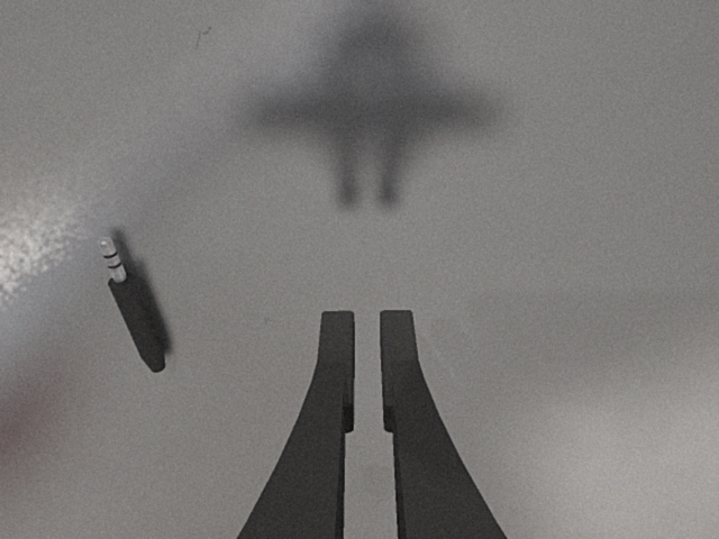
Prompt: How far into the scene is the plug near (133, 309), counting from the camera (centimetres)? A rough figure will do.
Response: 14

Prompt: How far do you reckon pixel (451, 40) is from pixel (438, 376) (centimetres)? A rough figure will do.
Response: 11

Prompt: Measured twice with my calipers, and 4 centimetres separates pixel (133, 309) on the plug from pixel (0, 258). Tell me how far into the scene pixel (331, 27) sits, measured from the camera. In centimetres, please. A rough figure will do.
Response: 10

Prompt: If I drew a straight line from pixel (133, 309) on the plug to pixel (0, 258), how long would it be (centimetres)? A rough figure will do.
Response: 4

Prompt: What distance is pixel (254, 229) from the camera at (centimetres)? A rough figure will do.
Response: 13

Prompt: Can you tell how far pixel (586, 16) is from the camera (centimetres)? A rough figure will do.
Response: 10

